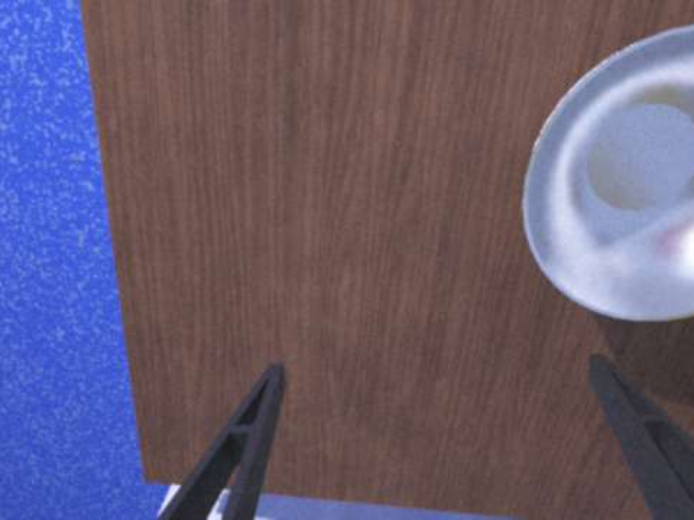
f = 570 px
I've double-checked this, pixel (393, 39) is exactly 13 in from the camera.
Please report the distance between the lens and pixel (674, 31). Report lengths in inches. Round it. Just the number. 10
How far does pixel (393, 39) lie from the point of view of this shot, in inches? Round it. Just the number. 13
